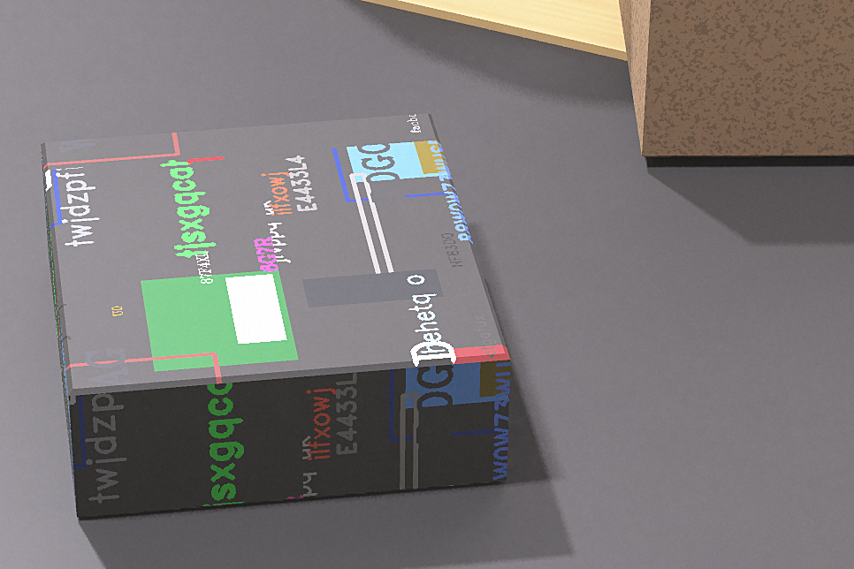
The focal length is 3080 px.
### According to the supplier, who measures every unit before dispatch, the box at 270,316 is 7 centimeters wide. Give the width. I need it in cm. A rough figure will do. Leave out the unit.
7

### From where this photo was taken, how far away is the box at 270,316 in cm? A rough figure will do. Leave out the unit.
49

